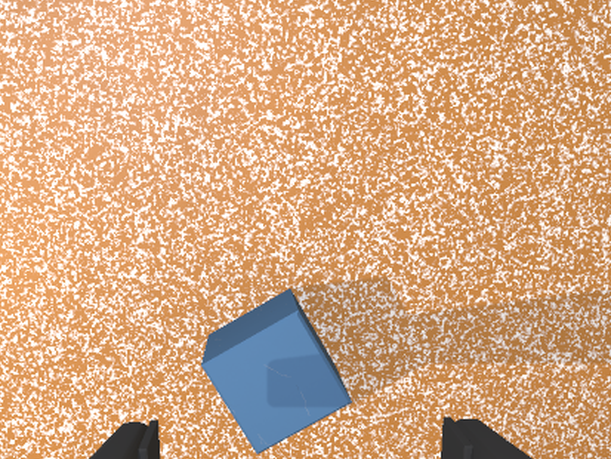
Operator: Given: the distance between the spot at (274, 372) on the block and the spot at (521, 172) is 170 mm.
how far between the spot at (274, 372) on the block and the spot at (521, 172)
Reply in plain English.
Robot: It's 170 mm.
